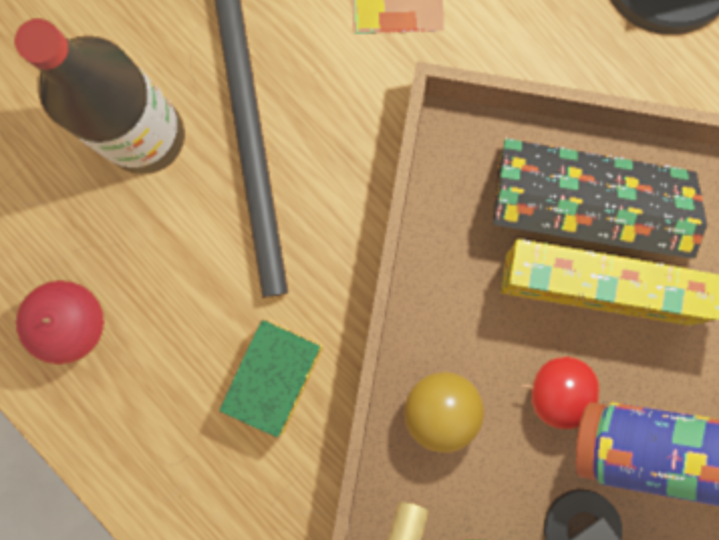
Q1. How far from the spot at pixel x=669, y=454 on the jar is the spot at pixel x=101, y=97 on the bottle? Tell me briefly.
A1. That's roughly 518 mm.

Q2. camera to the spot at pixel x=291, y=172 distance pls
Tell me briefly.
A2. Close to 1030 mm.

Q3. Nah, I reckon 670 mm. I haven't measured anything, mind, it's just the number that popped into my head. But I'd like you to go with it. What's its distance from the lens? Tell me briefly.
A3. 1030 mm from the camera.

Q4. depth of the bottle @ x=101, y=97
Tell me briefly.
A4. It's 823 mm away.

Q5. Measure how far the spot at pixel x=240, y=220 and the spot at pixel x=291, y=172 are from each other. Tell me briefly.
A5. Looks like 65 mm.

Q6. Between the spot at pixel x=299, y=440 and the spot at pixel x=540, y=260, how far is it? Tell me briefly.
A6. They're about 278 mm apart.

